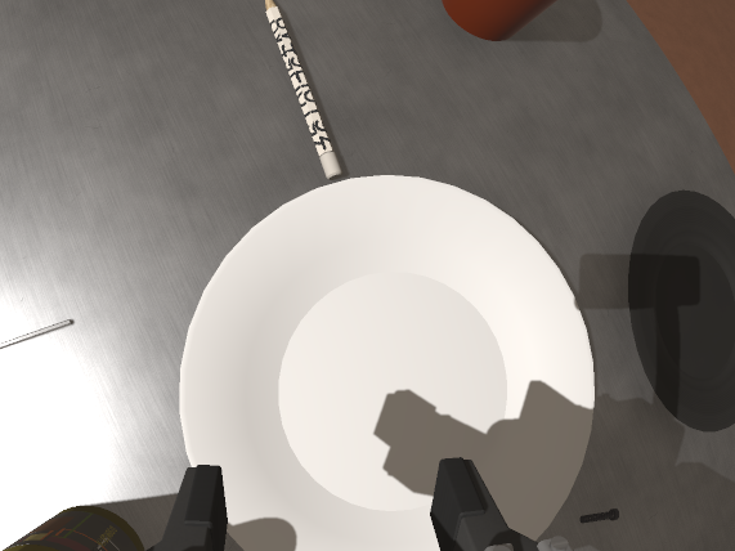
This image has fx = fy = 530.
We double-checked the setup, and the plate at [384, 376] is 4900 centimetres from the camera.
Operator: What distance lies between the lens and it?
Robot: About 27.4 centimetres, going by the photo. Is 4900 centimetres a typo?
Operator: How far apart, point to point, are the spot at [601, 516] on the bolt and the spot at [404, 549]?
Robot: About 13.2 centimetres
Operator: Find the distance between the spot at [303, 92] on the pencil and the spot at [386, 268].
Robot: About 11.2 centimetres
